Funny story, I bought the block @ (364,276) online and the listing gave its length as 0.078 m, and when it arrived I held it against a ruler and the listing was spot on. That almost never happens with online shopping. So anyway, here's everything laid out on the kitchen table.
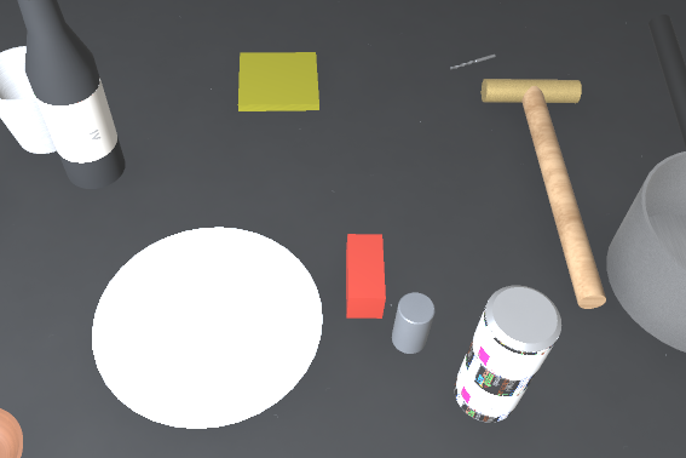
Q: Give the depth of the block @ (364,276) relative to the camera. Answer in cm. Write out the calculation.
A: Real span: about 7.8 cm (as stated)
Edge pixels: (365, 234), (365, 318)
Span in pixels = 318 - 234 = 84 px
Focal length: about 680 px
Distance from the camera = focal length * real span / span in pixels = 680 * 7.8 / 84 = 63.1 cm
